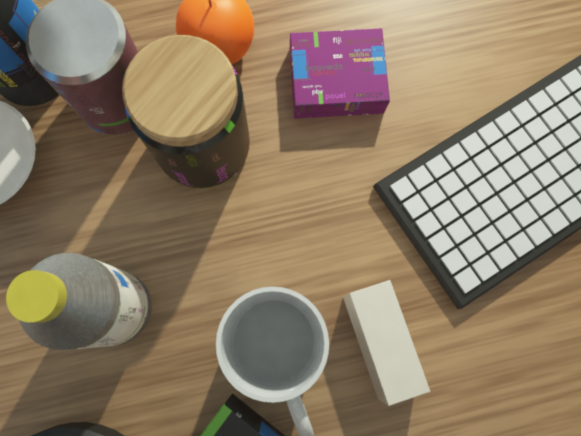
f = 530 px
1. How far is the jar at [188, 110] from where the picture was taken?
37.1 cm.
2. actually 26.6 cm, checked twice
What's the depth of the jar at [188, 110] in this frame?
26.6 cm.
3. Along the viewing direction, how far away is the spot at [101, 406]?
31.7 cm.
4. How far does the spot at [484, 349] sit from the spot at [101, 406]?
23.5 cm.
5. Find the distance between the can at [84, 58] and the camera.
27.8 cm.
